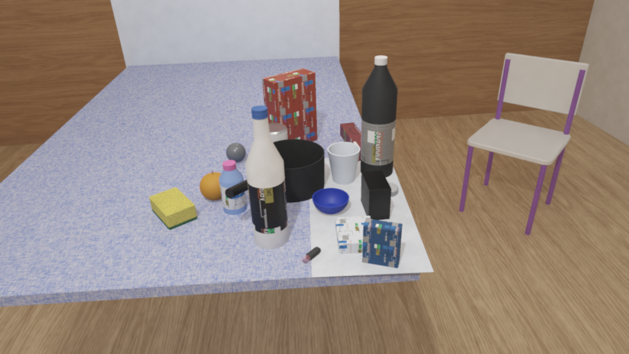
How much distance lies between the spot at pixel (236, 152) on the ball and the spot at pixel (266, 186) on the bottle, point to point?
16.7 inches
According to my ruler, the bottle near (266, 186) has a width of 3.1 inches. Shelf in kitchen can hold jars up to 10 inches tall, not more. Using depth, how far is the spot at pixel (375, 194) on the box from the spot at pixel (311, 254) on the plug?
8.7 inches
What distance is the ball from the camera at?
55 inches
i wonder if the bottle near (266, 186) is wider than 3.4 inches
no
